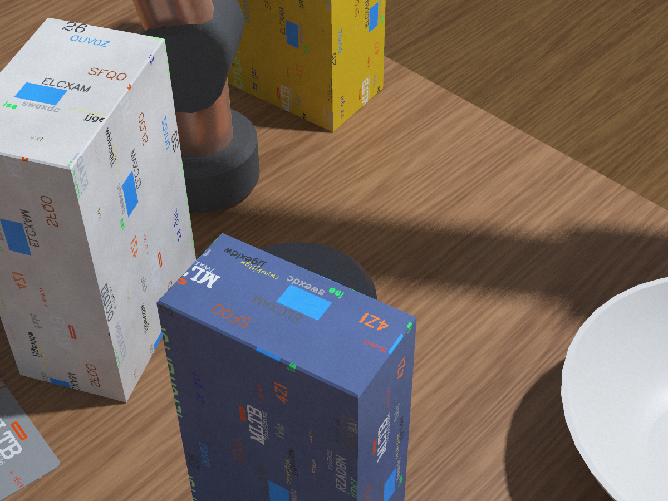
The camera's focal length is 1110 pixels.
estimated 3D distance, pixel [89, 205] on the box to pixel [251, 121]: 264 mm.
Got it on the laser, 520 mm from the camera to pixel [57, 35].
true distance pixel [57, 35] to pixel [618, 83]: 1563 mm.
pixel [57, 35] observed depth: 520 mm.
